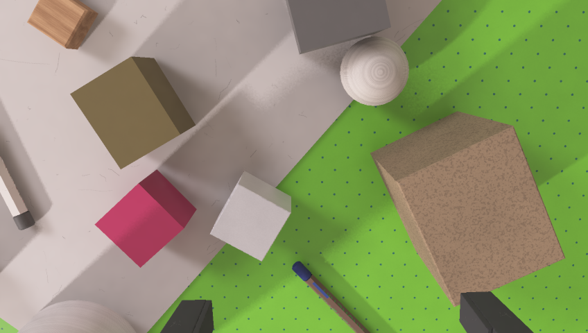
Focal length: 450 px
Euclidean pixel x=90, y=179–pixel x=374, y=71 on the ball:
8in
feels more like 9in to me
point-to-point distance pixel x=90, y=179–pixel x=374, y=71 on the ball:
8in
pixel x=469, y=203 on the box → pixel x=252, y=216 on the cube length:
5in
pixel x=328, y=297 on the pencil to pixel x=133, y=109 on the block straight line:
7in
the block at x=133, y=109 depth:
10in
